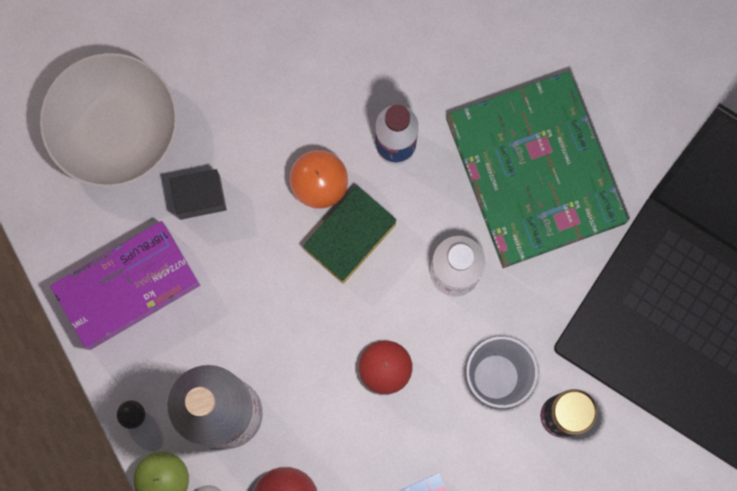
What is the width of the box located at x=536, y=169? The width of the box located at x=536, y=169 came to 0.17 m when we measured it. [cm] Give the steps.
Actual size ≈ 17.0 cm (from the question)
Answer: 17.0 cm
